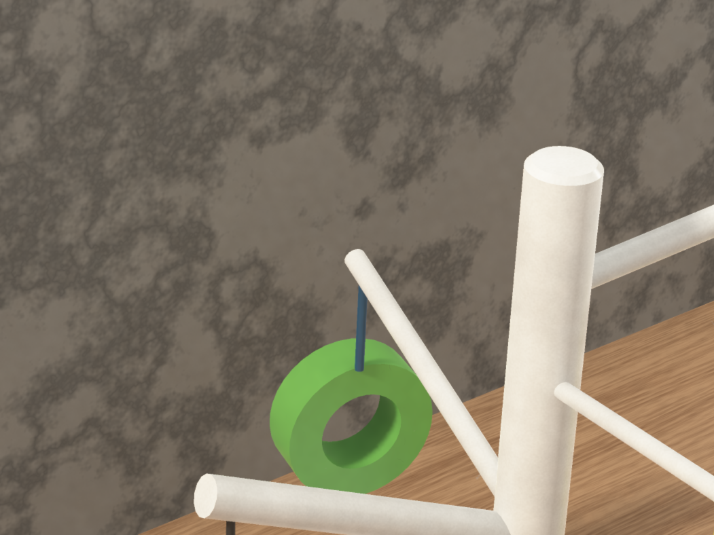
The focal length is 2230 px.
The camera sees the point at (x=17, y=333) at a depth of 86 centimetres.
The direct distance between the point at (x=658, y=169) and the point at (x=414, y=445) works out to 28 centimetres.
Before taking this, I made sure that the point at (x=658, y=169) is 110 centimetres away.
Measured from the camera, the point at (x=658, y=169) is 110 centimetres away.
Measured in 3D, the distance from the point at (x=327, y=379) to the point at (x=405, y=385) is 3 centimetres.
